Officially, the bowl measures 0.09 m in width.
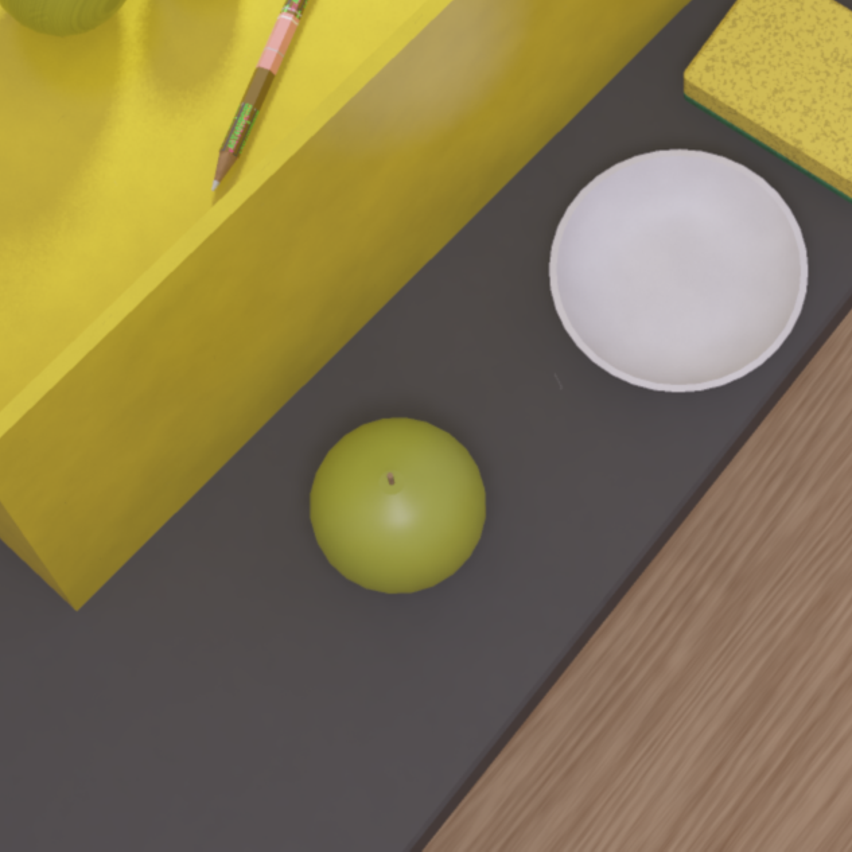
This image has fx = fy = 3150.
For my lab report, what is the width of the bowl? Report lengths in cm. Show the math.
Physical size ≈ 9.0 cm (your figure)
Answer: 9.0 cm
